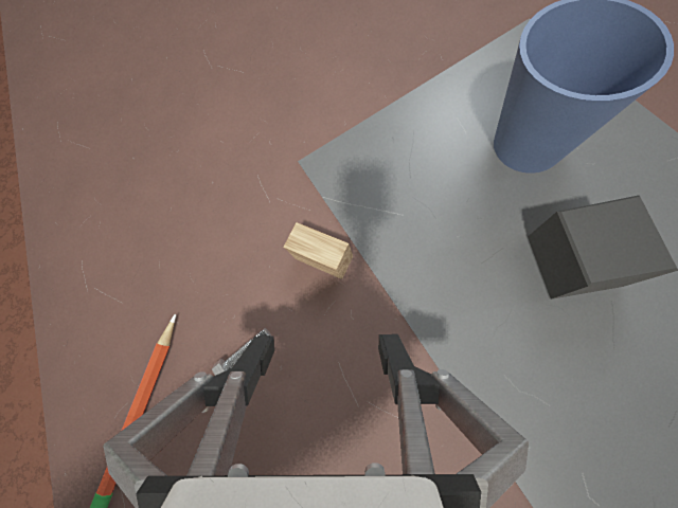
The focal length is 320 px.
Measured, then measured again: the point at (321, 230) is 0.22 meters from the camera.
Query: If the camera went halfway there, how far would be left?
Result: 0.11 meters
